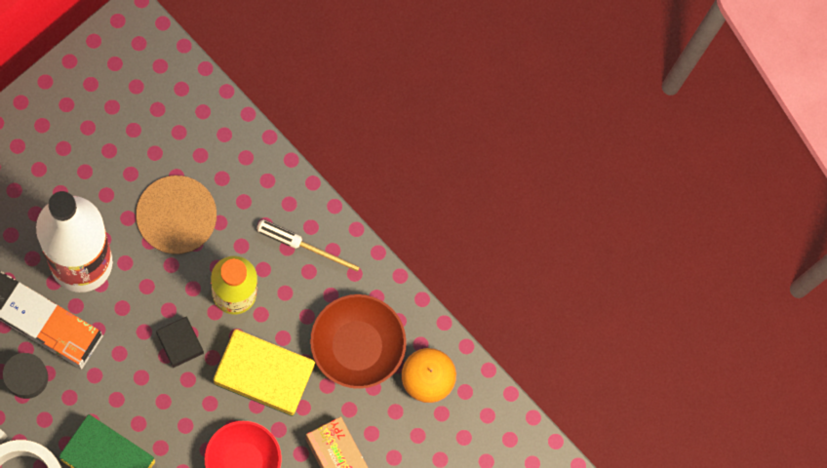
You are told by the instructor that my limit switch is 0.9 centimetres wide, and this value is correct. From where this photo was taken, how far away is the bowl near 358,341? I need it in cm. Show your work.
Physical span ≈ 11.4 cm
Endpoints: (311, 341), (405, 341)
Span in pixels = 405 − 311 = 94 px
Focal length ≈ 2240 px
Distance from the camera = focal length × physical span / span in pixels = 2240 × 11.4 / 94 = 271.7 cm
